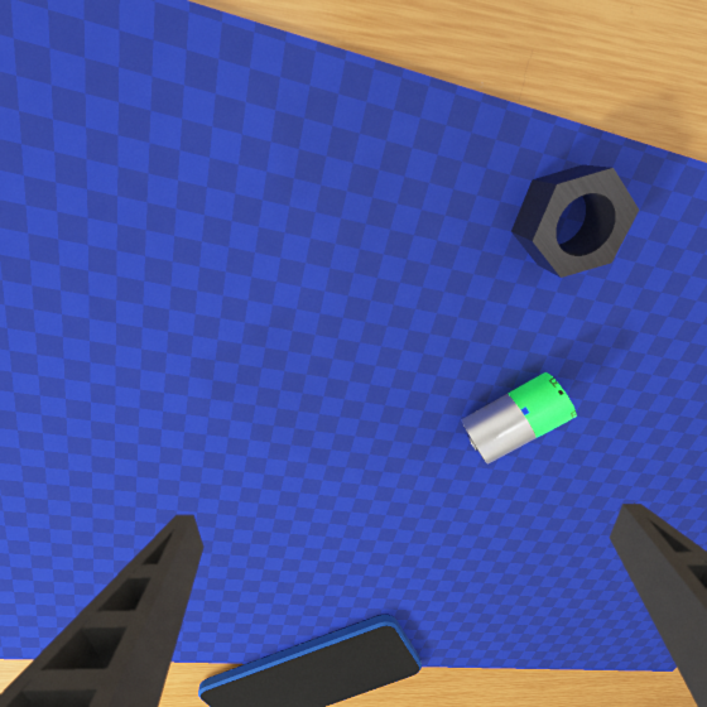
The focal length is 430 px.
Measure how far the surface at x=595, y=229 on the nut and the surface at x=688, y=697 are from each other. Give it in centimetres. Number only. 50.3
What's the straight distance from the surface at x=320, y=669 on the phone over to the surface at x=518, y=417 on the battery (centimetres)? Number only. 24.5
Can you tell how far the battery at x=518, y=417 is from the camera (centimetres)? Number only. 21.3
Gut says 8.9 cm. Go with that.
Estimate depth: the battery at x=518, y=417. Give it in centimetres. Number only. 21.3
